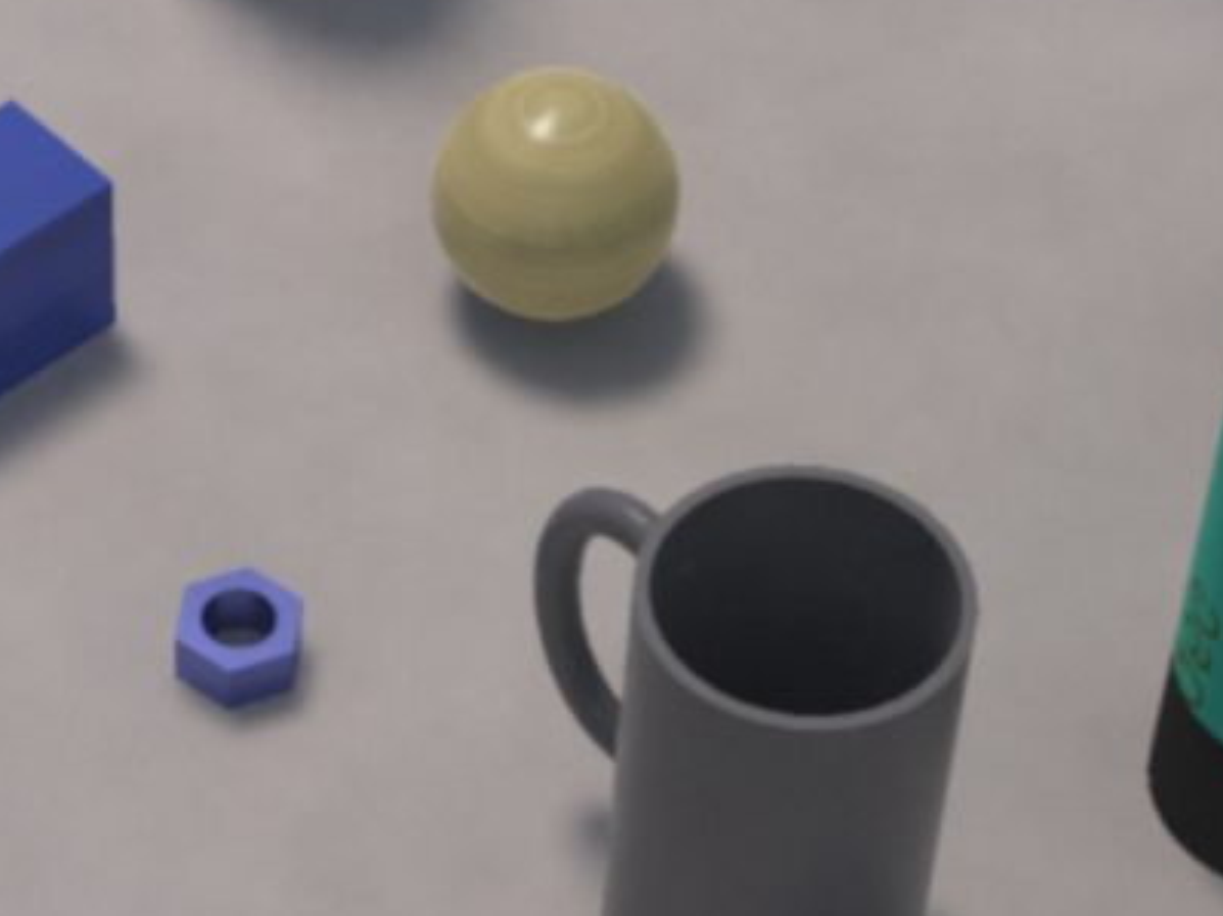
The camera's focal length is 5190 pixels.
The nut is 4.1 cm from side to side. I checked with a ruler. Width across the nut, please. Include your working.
Real size ≈ 4.1 cm (given)
No estimate is needed, so the answer is 4.1 cm.
